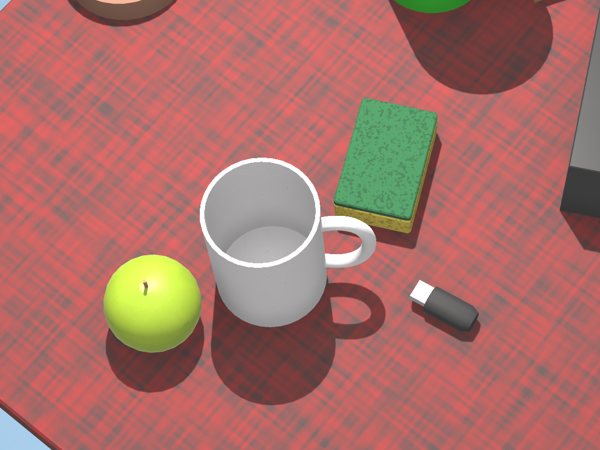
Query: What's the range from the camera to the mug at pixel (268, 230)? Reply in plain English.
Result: It's about 1.233 m away.
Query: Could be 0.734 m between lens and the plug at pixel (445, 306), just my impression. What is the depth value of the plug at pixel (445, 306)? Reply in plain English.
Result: Roughly 1.187 m from the viewpoint.
